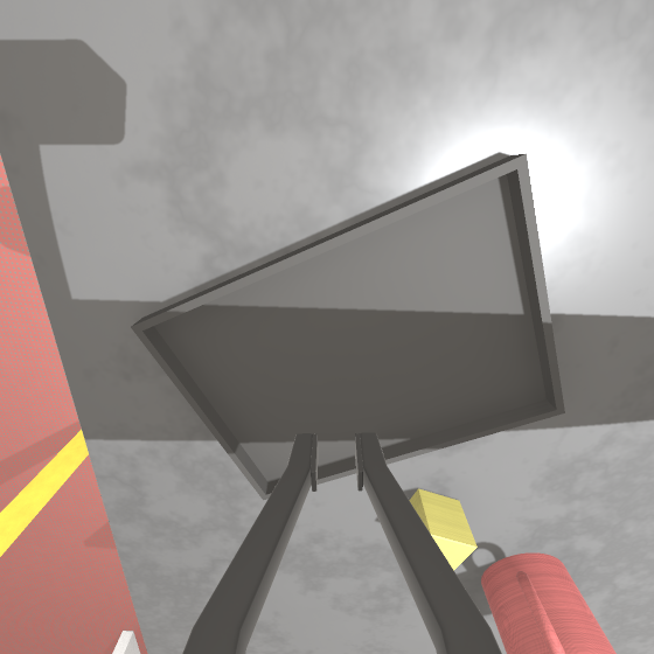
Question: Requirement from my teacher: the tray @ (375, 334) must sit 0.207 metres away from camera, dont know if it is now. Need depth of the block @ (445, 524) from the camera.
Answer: 0.259 metres

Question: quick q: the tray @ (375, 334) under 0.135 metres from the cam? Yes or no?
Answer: no

